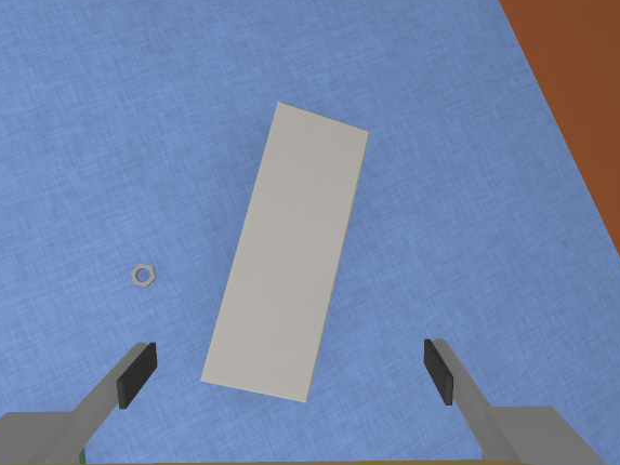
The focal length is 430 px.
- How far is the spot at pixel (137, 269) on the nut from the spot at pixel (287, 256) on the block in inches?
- 3.6 in
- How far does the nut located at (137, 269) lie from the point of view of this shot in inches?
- 10.3 in
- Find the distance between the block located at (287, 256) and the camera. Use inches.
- 10.1 in
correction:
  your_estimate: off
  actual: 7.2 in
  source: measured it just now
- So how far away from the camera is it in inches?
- 7.2 in
